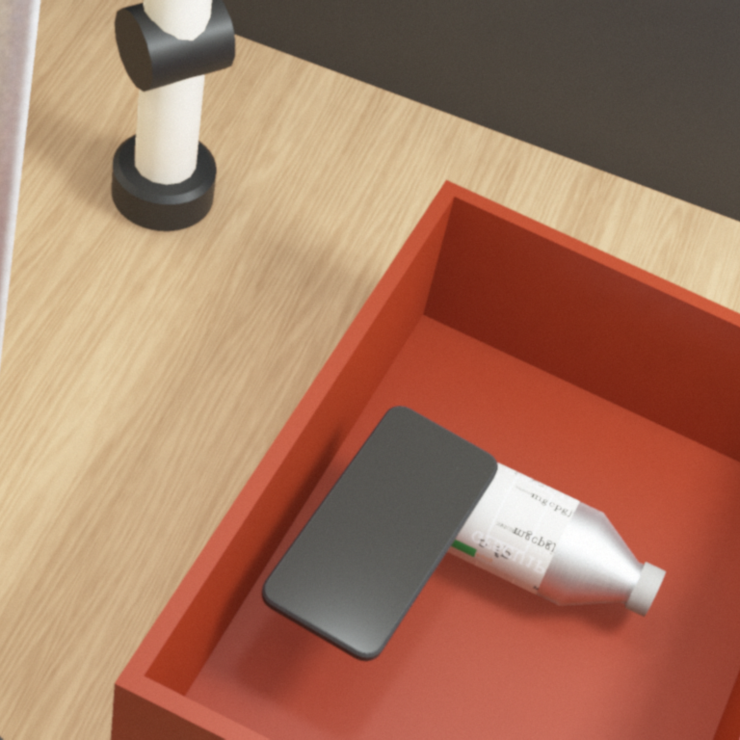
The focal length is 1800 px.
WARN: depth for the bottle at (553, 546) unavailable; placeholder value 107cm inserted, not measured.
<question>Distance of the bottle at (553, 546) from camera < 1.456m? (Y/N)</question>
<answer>Y</answer>
